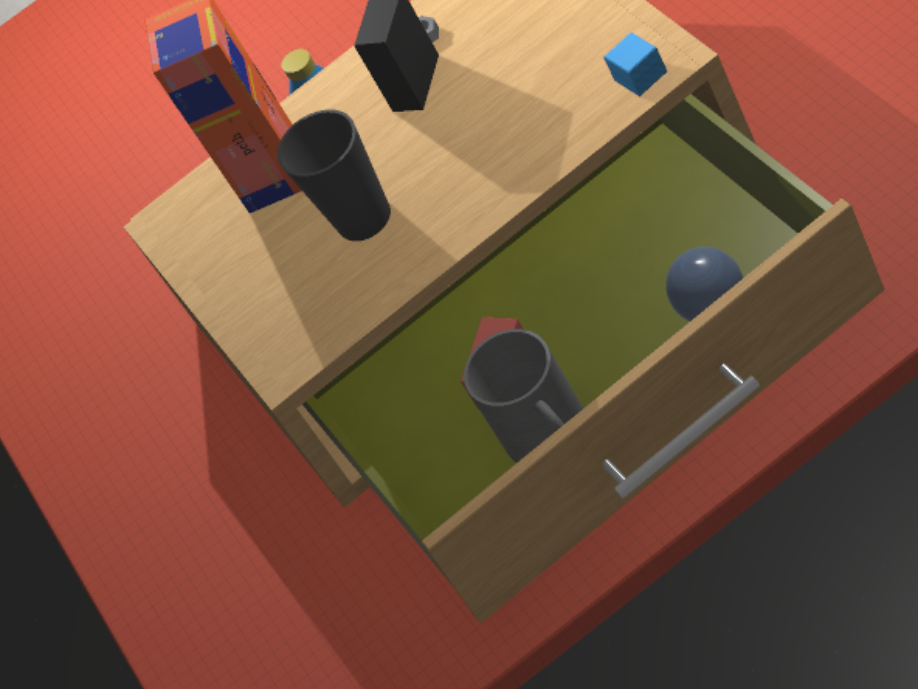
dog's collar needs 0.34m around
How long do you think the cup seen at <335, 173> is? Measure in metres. 0.12
